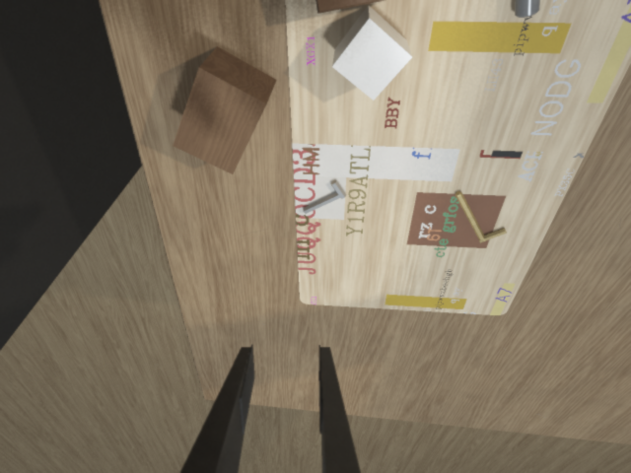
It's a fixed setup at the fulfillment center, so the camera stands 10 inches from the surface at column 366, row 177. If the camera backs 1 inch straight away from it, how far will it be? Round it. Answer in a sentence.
That would be 11 inches.

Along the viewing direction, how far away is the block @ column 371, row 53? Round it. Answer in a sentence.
The depth is 7 inches.

